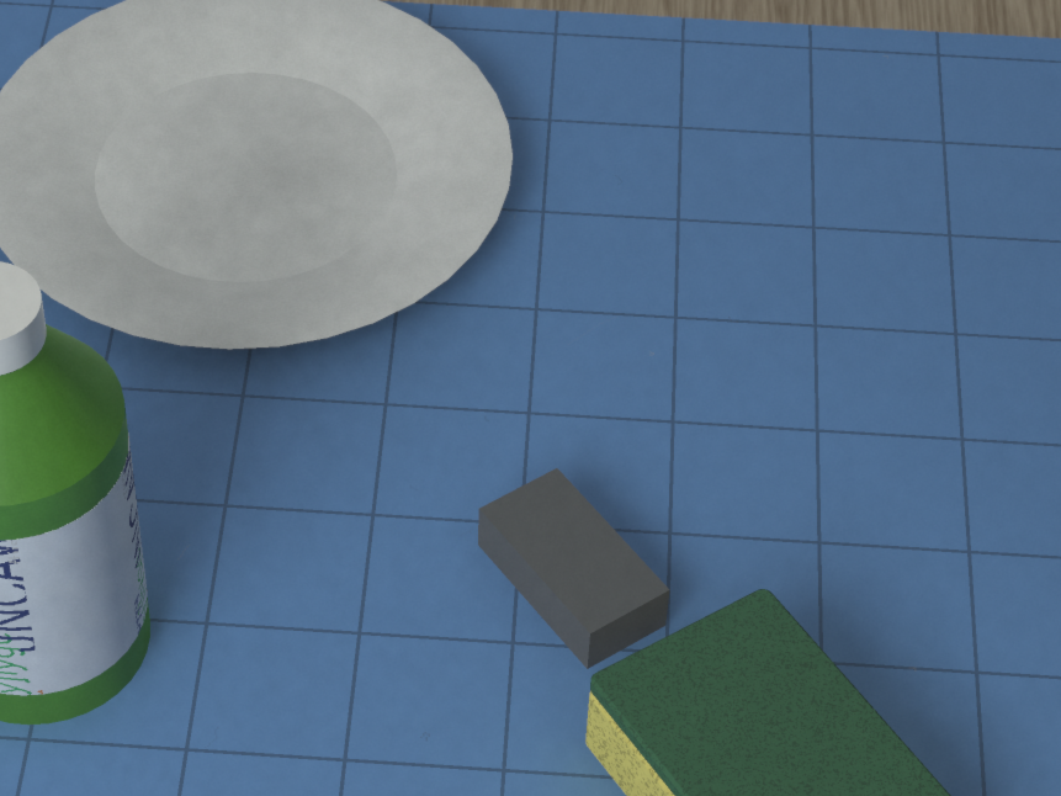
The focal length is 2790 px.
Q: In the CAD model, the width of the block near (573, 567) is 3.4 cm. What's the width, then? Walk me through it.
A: True size ≈ 3.4 cm (as stated)
There's nothing to calculate: the width is 3.4 cm.
